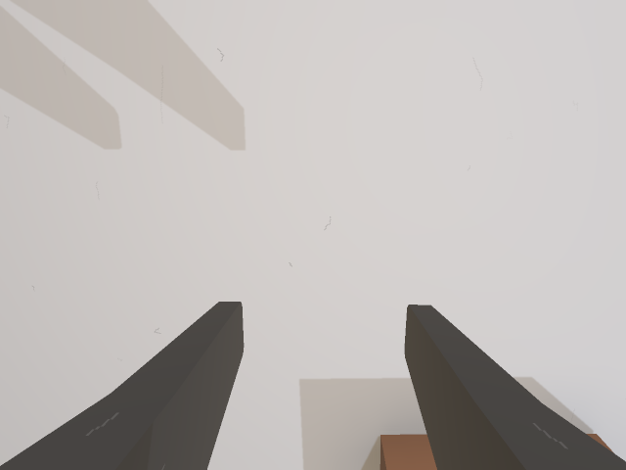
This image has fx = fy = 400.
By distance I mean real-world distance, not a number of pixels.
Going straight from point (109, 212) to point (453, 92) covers 16.6 cm.
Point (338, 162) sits 18.2 cm from the camera.
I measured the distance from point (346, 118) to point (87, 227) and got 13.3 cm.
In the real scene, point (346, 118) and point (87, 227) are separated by 13.3 cm, point to point.
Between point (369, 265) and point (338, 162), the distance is 5.1 cm.
